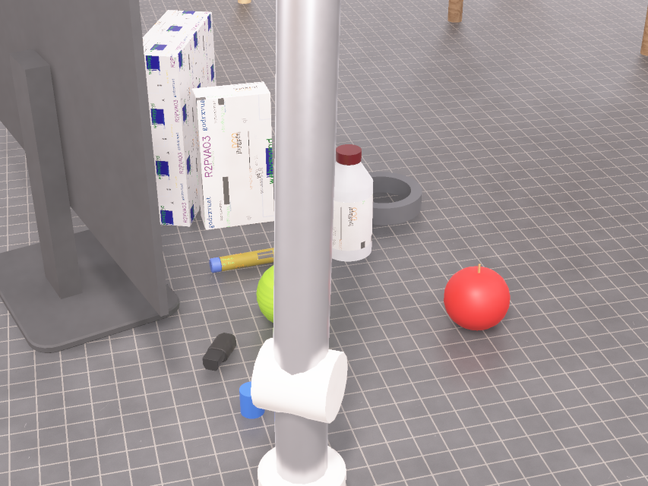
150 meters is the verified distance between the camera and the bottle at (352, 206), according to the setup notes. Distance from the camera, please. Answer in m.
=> It looks closer to 1.206 meters, so I'd double-check that 150 meters.
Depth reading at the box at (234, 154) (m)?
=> 1.268 meters
